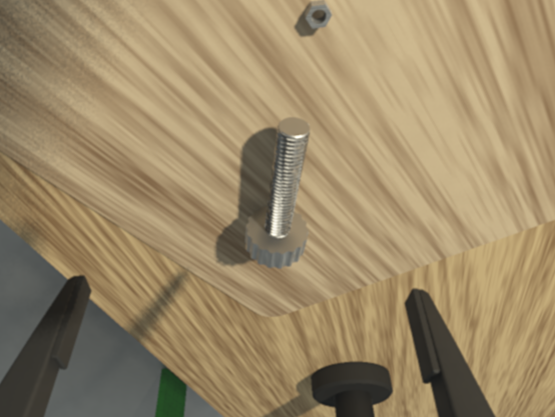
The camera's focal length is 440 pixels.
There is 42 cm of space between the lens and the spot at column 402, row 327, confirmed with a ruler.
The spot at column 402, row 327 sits 42 cm from the camera.
